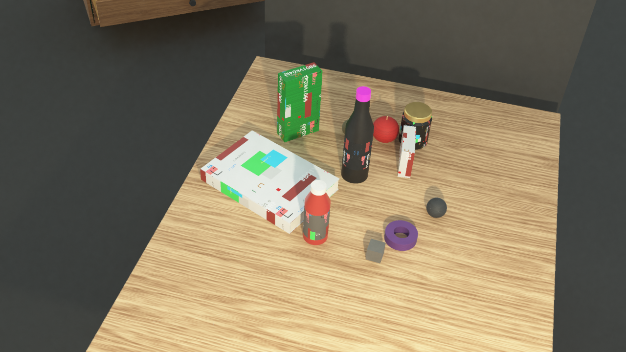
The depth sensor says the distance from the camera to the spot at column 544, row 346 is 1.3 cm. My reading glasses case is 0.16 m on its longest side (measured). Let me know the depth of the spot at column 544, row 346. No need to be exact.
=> 1.3 cm can't be right. It looks like about 1.3 m.
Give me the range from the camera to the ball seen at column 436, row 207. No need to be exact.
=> 1.5 m
